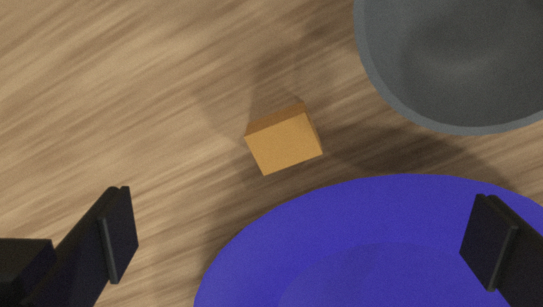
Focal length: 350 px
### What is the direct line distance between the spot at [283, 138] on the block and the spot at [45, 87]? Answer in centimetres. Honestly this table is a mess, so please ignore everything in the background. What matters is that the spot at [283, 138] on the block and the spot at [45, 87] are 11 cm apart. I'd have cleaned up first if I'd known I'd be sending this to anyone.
No need to estimate: it's 11 cm.

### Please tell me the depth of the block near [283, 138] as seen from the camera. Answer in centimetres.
It's 14.8 cm away.

